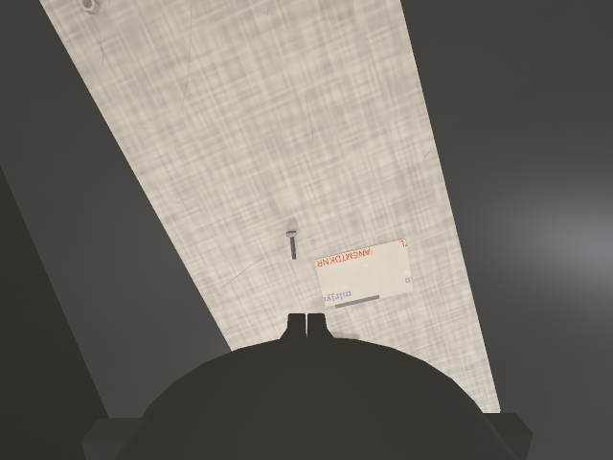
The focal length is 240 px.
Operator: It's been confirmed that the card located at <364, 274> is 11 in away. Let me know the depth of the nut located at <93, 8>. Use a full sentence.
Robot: The distance between the lens and the nut located at <93, 8> is 8.2 in.
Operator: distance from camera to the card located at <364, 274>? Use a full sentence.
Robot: Relative to the camera, the card located at <364, 274> sits at a depth of 11 in.
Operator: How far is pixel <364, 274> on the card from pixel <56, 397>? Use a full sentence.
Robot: Going straight from pixel <364, 274> on the card to pixel <56, 397> covers 88.7 in.
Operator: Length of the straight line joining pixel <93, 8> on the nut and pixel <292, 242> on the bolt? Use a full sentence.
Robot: A straight line from pixel <93, 8> on the nut to pixel <292, 242> on the bolt would be 10.6 in long.
